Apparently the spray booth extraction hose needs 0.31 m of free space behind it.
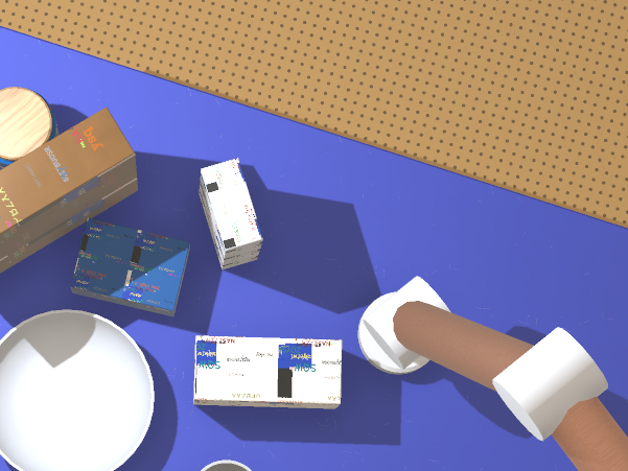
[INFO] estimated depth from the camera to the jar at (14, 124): 2.65 m
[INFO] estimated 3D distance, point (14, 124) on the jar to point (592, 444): 0.79 m
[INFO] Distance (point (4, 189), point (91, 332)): 0.28 m
